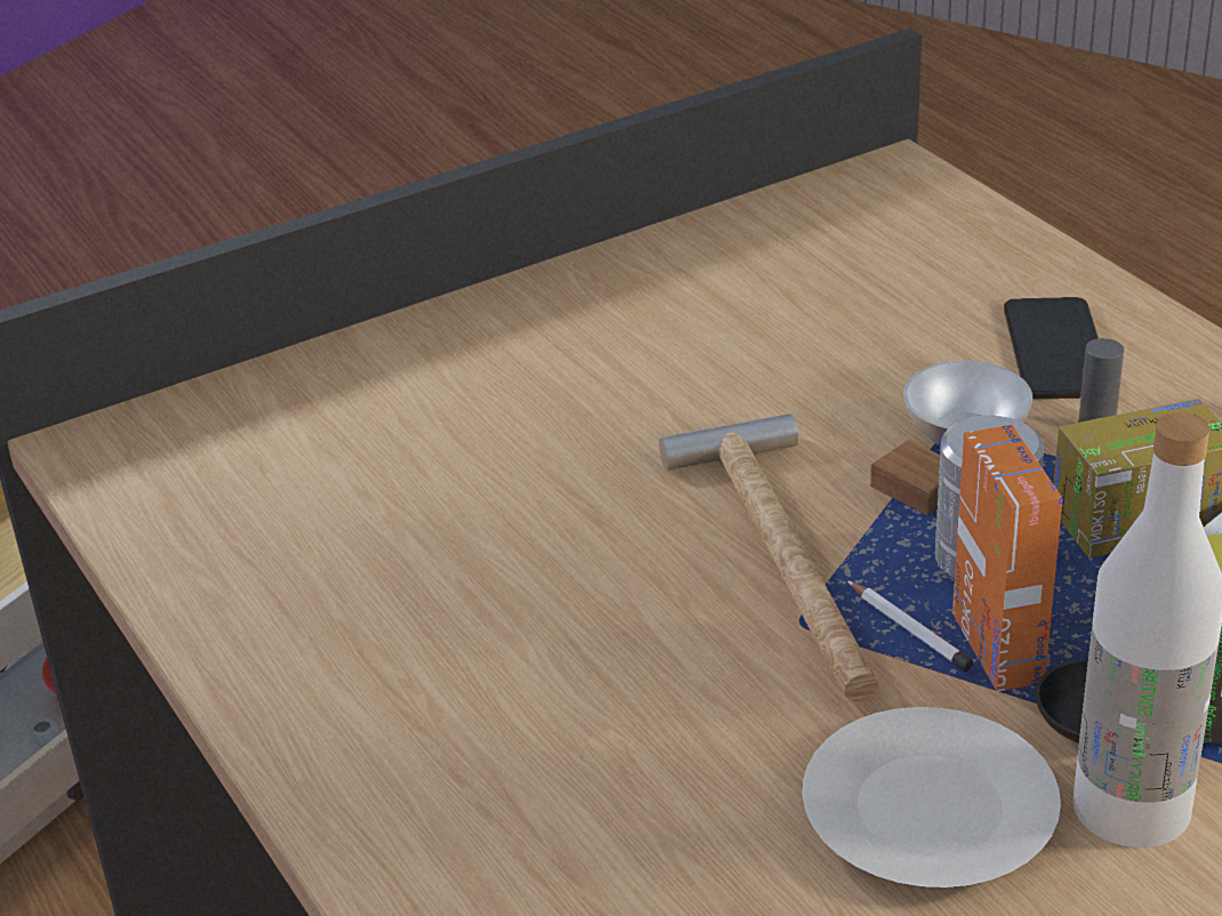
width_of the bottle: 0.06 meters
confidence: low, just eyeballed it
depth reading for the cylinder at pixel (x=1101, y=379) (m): 1.71
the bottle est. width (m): 0.07
